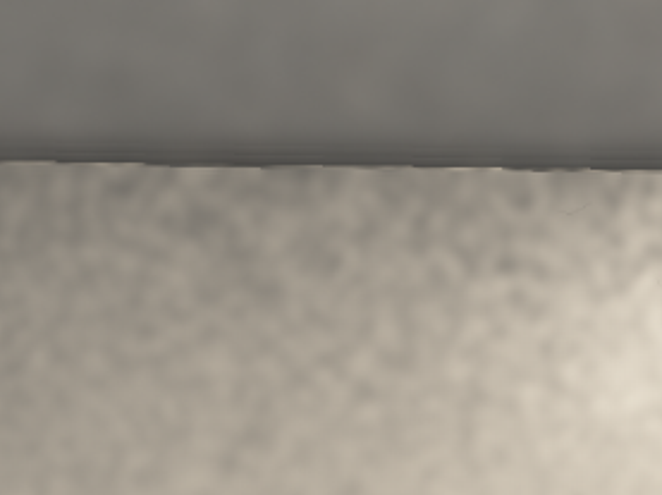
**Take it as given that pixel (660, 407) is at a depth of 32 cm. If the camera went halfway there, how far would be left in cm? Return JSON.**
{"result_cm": 16}

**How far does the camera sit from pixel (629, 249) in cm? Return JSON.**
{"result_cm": 33.7}

